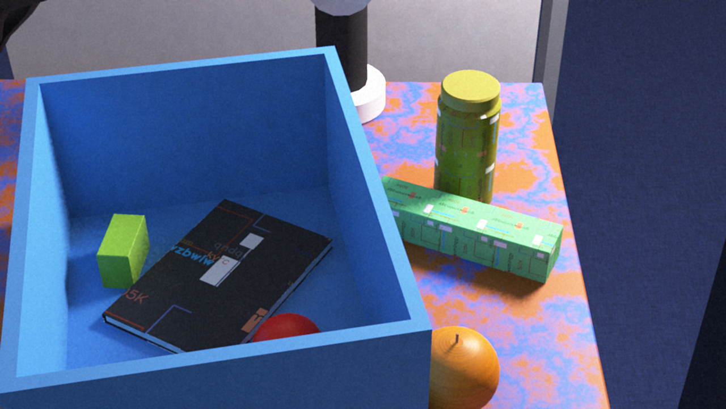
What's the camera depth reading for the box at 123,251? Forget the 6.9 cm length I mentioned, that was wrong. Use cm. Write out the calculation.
Physical size: about 7.5 cm
Edges: (109, 287), (136, 215)
Size in pixels = sqrt((136 - 109)^2 + (287 - 215)^2) = 77 px
Focal length: about 1050 px
Distance from the camera = focal length * physical size / size in pixels = 1050 * 7.5 / 77 = 102.3 cm
